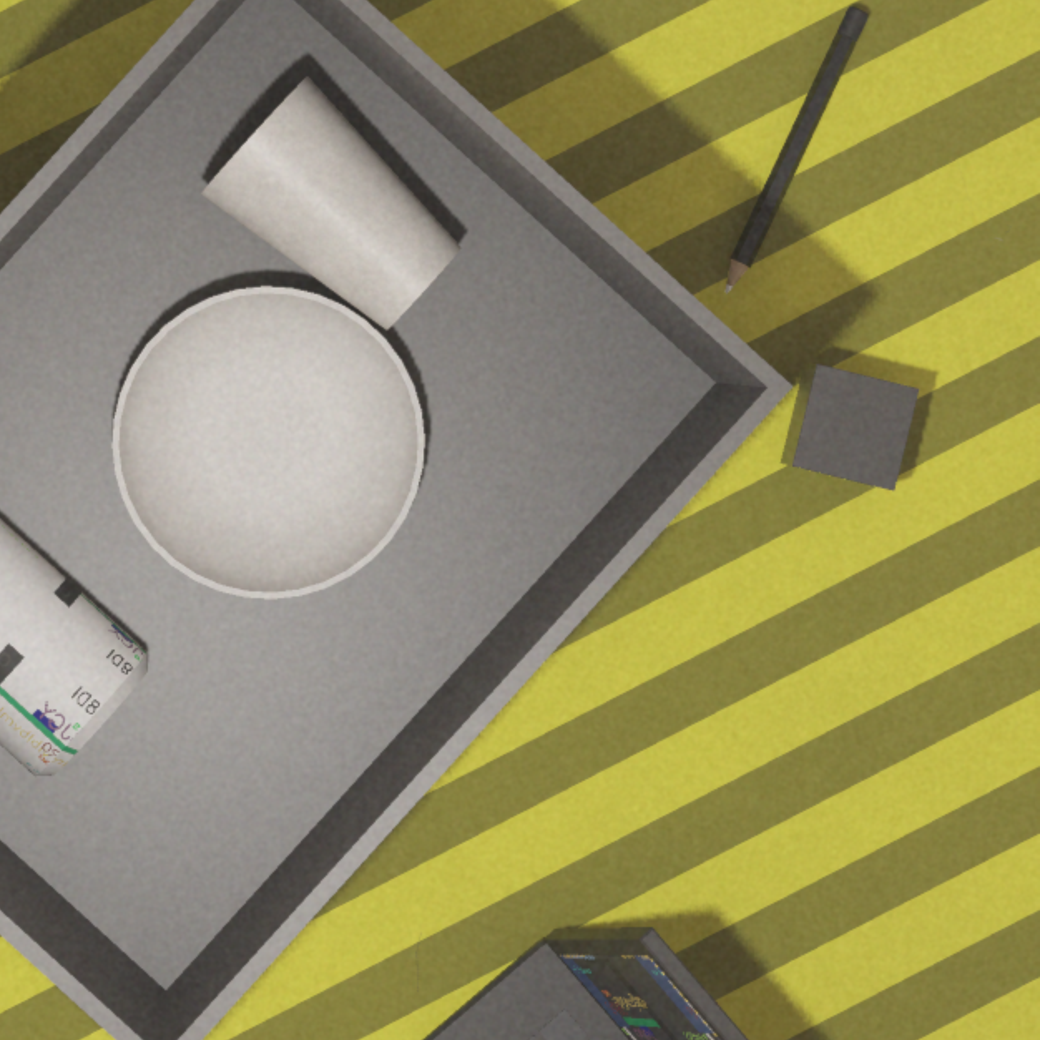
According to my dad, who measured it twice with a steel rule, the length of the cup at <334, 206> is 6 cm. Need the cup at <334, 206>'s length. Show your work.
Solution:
True size ≈ 6.0 cm, as given
No estimate is needed, so the answer is 6.0 cm.
